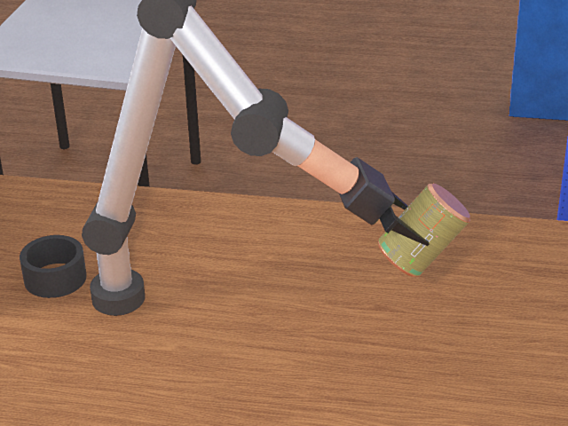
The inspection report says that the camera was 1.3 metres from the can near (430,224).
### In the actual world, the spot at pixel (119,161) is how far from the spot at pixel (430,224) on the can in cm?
~35cm.

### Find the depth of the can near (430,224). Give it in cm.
130cm.

